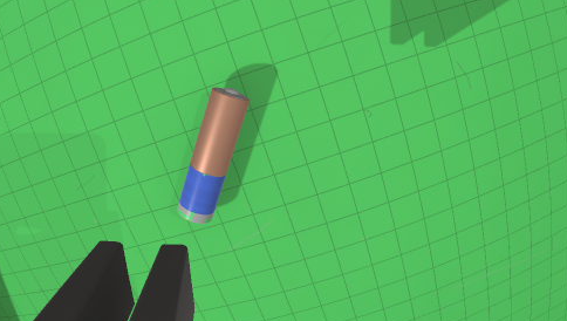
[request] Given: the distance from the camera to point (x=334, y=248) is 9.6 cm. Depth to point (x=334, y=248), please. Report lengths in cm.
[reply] 9.6
